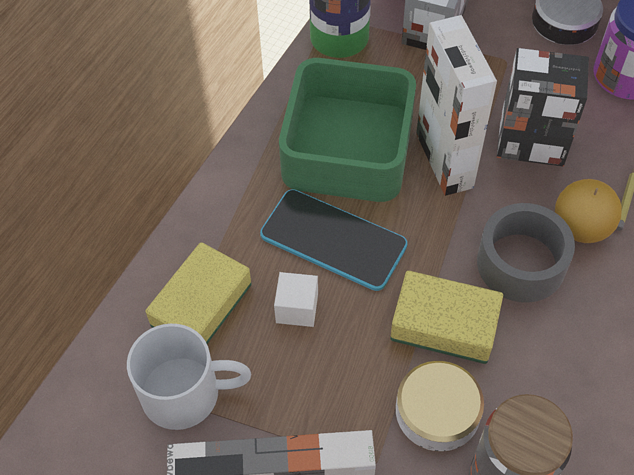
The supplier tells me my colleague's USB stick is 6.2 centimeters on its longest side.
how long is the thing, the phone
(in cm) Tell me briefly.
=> Looks like 15.4 centimeters.
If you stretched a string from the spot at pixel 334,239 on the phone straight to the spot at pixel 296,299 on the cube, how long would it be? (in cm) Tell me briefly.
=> Somewhere around 10.6 centimeters.
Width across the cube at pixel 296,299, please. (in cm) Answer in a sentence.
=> My estimate is 4.3 centimeters.
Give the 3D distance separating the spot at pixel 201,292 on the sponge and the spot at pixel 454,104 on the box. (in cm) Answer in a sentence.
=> It's about 32.7 centimeters.
